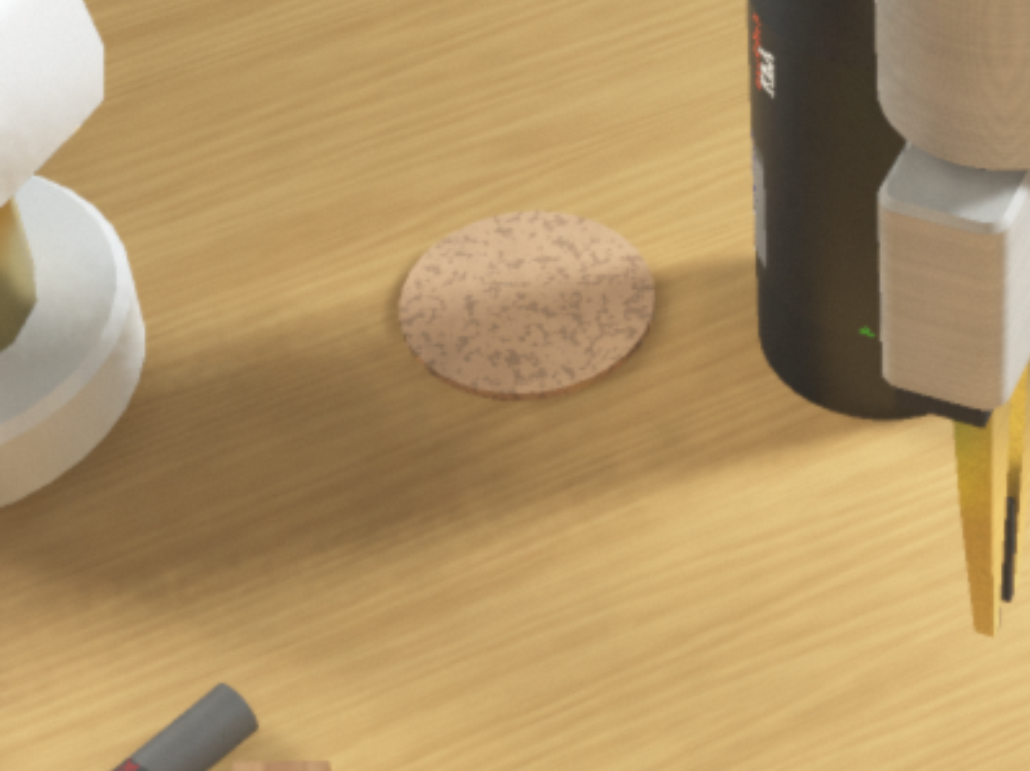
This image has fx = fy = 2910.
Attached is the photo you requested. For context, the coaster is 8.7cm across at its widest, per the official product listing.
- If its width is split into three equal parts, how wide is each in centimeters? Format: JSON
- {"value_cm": 2.9}
